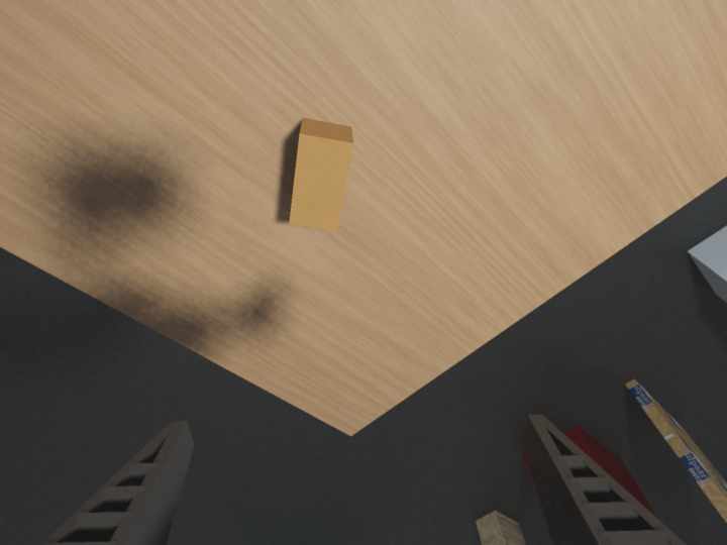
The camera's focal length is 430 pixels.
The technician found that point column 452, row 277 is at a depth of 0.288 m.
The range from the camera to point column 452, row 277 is 0.288 m.
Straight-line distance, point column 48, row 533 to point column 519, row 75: 2.037 m.
